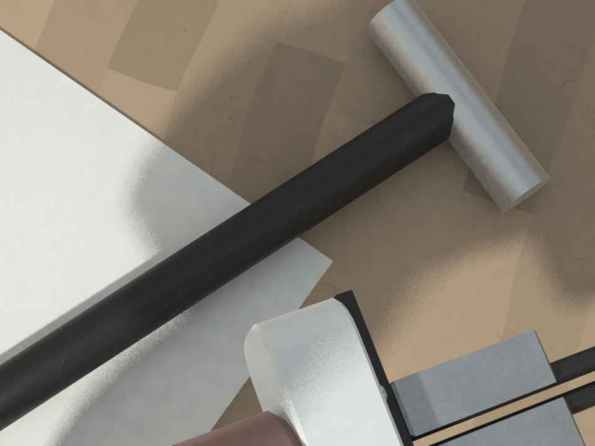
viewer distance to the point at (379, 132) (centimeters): 48.3
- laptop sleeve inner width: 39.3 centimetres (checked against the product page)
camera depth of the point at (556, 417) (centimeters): 31.4
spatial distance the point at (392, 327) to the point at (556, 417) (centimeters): 17.6
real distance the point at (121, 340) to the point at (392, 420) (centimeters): 19.5
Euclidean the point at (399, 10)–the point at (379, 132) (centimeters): 6.1
